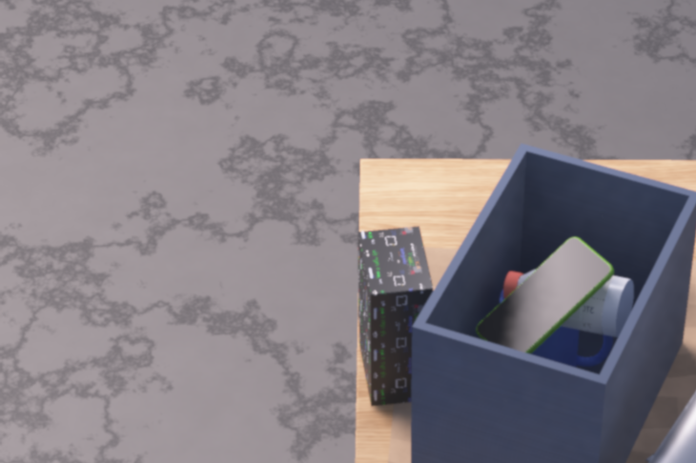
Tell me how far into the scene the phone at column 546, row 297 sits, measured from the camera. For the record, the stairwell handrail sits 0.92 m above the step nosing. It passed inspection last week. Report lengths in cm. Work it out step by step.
Physical span ≈ 13.8 cm
Edges: (498, 344), (596, 252)
Span in pixels = sqrt((596 - 498)^2 + (344 - 252)^2) = 134 px
Focal length ≈ 2410 px
Distance from the camera = focal length * physical span / span in pixels = 2410 * 13.8 / 134 = 248.2 cm
